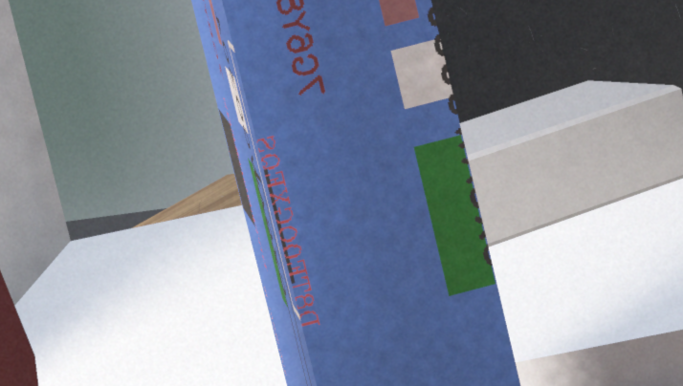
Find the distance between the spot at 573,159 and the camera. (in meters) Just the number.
0.953

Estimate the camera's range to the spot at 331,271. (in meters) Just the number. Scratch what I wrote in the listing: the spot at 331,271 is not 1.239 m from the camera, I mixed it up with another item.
0.614

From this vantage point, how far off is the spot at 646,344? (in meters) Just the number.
0.799

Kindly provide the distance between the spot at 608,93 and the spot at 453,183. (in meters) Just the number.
0.374

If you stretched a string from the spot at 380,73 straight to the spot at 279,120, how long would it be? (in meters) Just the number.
0.021

